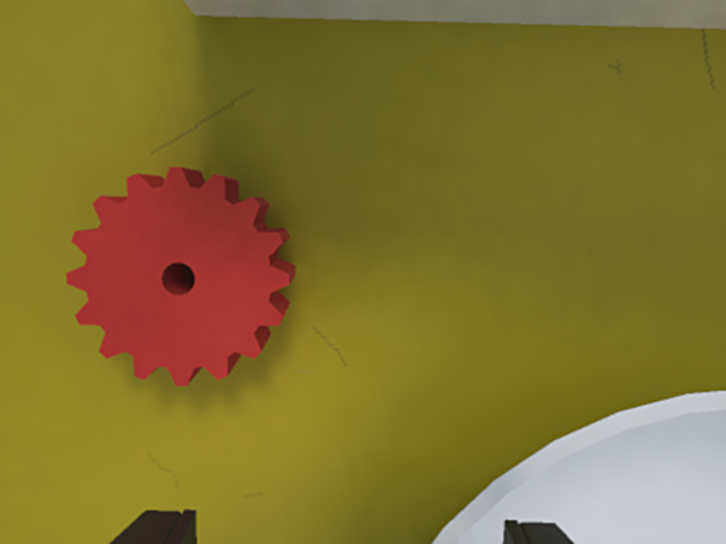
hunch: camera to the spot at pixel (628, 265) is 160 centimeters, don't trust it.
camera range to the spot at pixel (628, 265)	11.9 centimeters
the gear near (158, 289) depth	10.3 centimeters
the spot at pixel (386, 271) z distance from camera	11.7 centimeters
